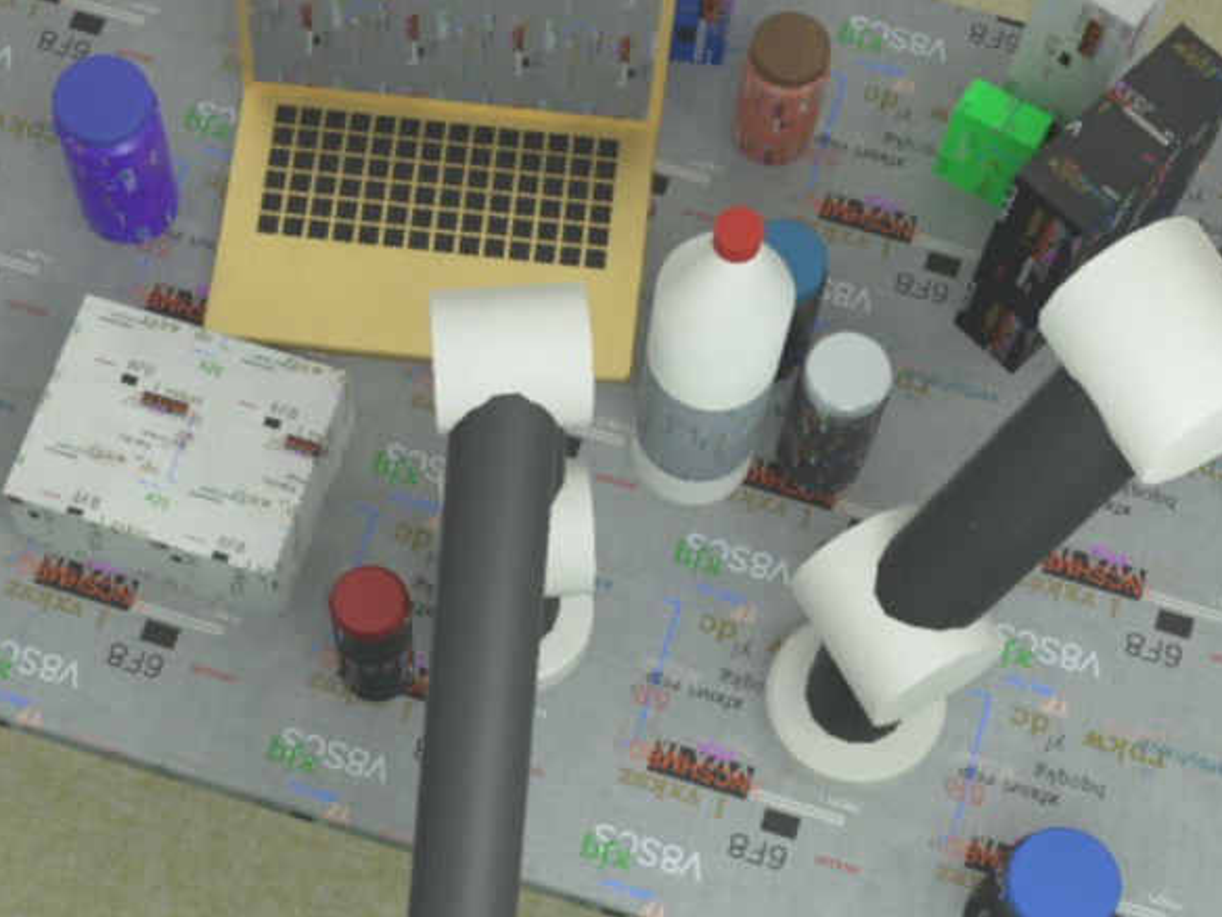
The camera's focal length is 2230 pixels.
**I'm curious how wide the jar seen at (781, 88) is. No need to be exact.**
6 cm

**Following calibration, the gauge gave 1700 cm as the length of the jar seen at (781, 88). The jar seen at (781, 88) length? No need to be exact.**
I think there's been a mix-up: it looks like 12 cm, not 1700 cm.

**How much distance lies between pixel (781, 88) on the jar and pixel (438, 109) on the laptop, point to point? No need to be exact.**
27 cm

